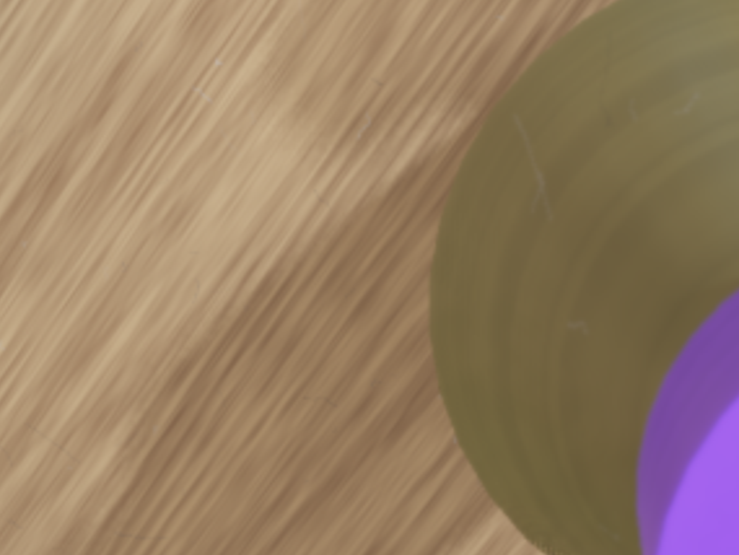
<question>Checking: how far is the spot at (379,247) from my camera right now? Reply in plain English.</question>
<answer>The depth is 229 mm.</answer>
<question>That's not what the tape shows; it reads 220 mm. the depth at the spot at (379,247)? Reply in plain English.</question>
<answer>The depth is 220 mm.</answer>
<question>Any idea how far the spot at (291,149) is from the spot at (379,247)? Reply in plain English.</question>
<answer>Straight line: 26 mm.</answer>
